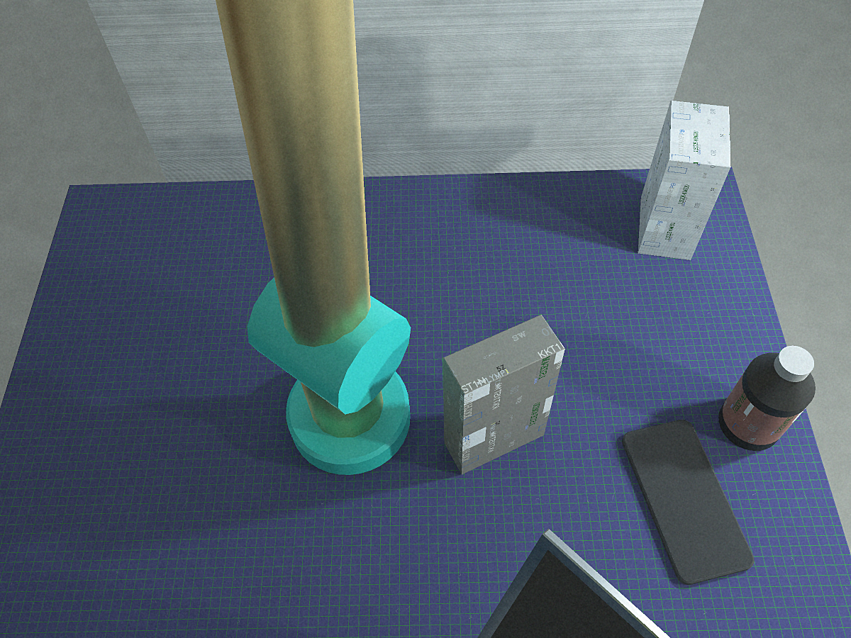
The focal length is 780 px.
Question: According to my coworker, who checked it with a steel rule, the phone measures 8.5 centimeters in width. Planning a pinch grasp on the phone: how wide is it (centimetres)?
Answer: 8.5

